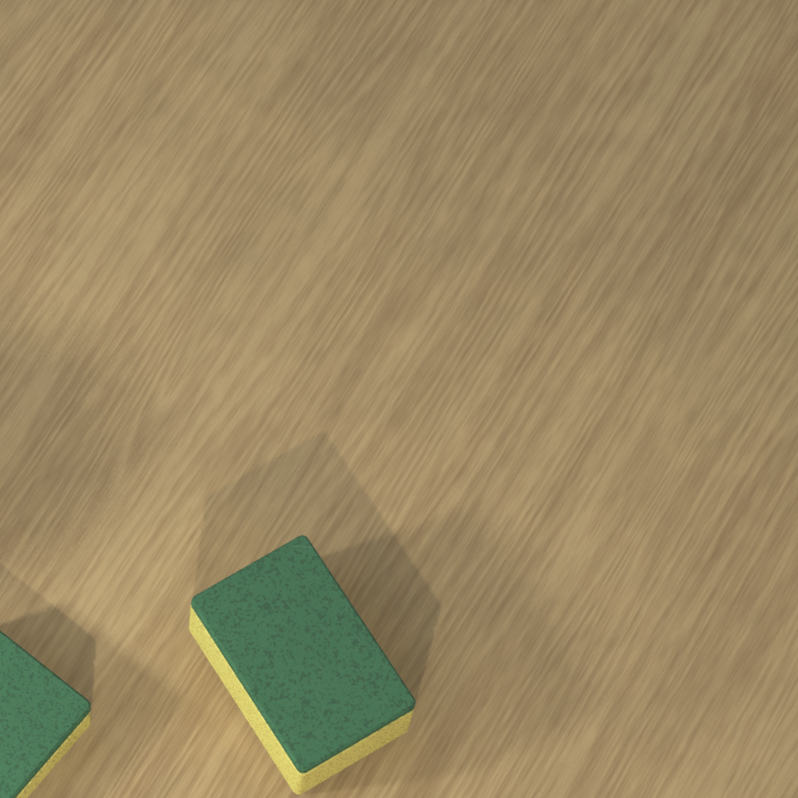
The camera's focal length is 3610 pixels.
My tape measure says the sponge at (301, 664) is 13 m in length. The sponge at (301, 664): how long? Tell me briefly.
Roughly 0.09 m. The 13 m figure must have the wrong number or unit.

